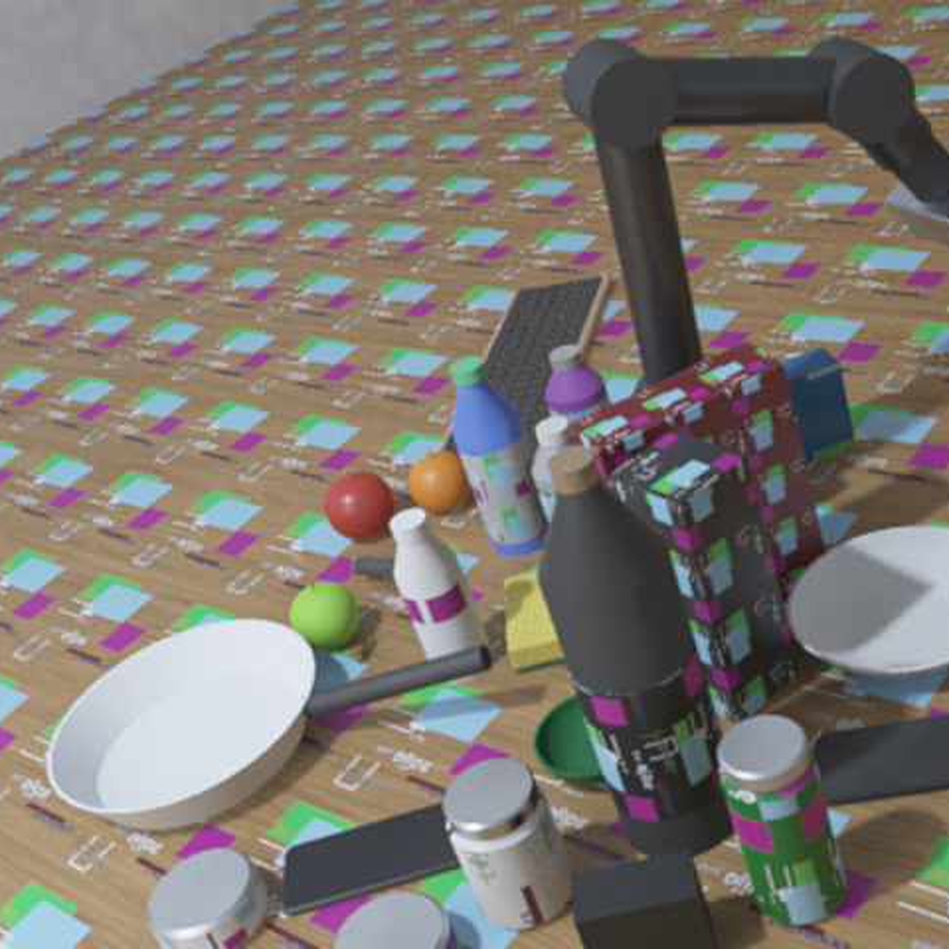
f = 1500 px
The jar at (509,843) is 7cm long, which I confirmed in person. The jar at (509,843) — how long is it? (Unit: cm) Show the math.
Actual span = 7.0 cm (from the question)
So the length is 7.0 cm.
